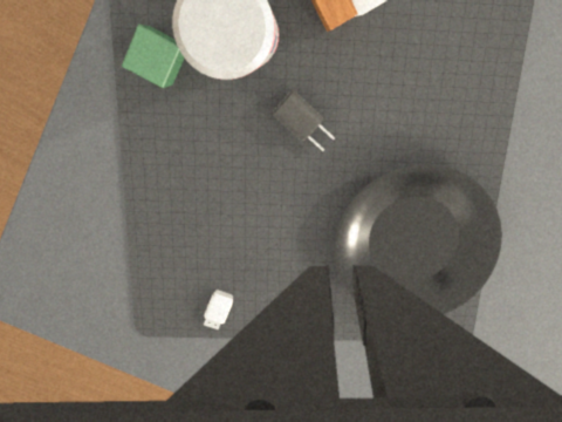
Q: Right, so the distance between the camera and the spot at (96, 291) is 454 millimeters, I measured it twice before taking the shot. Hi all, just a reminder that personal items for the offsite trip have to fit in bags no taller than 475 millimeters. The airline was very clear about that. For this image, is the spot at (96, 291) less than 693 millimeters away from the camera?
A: yes
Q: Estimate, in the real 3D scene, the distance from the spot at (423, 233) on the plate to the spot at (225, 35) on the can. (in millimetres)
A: 259 millimeters
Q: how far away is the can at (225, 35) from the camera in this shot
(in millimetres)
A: 251 millimeters
